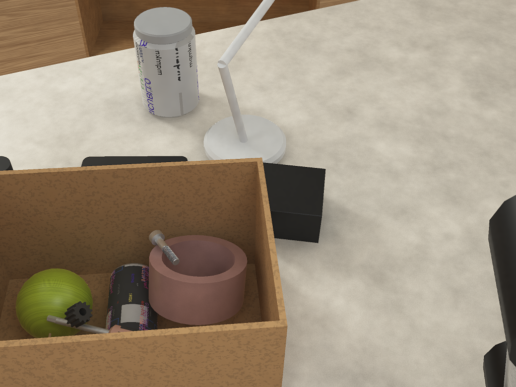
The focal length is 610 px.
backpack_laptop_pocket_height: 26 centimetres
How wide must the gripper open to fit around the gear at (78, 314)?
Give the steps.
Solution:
Distance from the camera ≈ 58.3 cm
Edge pixels: (67, 320), (88, 308)
Span in pixels = √((88 − 67)² + (320 − 308)²) = 24 px
True span = distance from the camera × span in pixels / focal length = 58.3 × 24 / 610 = 2.3 cm
